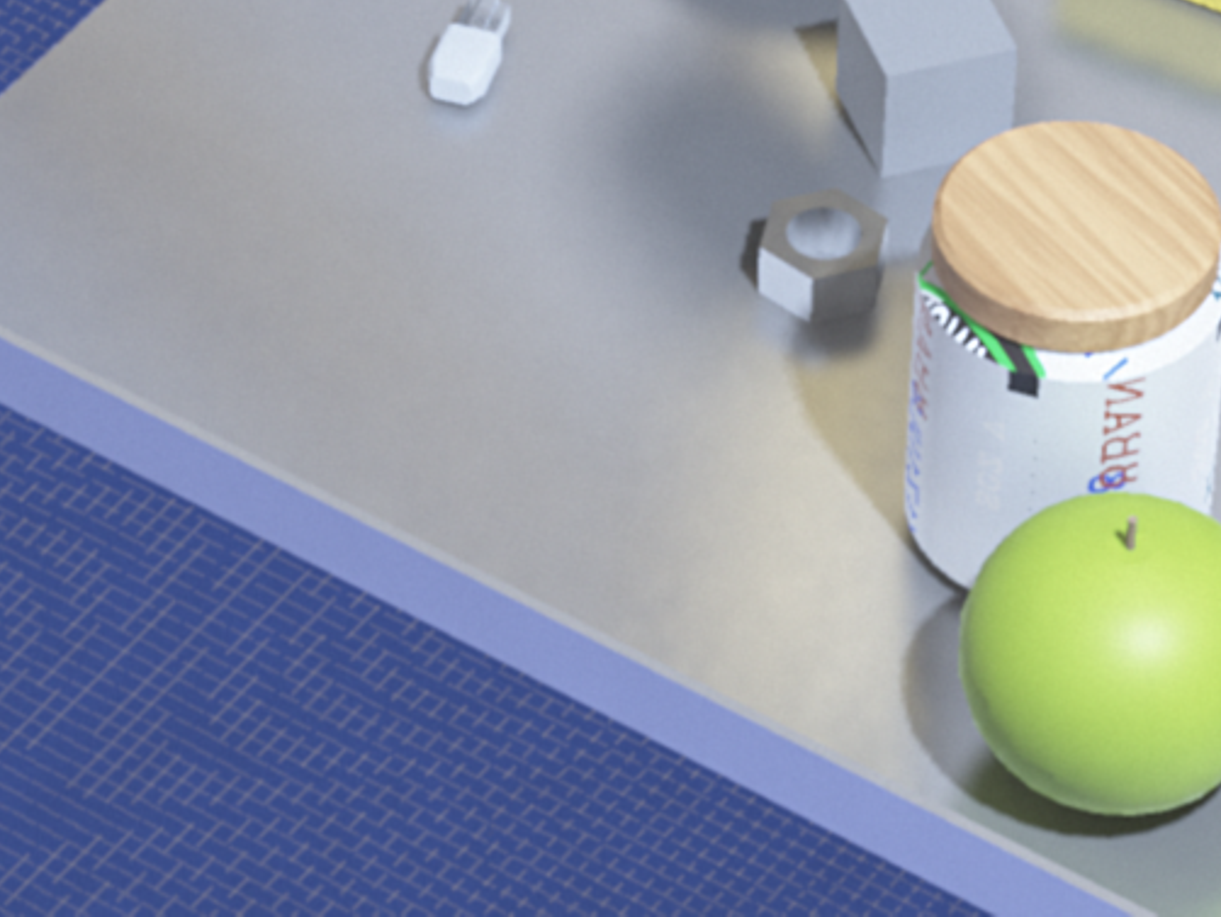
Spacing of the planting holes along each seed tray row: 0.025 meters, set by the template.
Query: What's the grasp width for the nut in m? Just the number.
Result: 0.03
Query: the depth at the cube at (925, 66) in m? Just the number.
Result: 2.09
